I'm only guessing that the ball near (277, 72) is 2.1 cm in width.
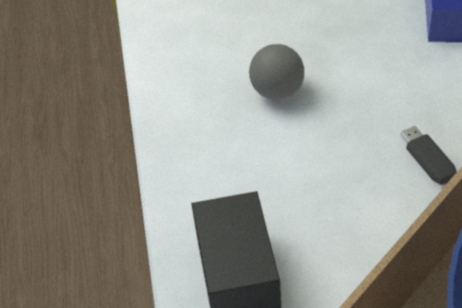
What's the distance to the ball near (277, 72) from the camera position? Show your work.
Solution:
True size ≈ 3.8 cm
Endpoints: (249, 71), (304, 71)
Size in the image = 304 − 249 = 55 px
Focal length ≈ 890 px
Depth = focal length × true size / size in the image = 890 × 3.8 / 55 = 61.5 cm
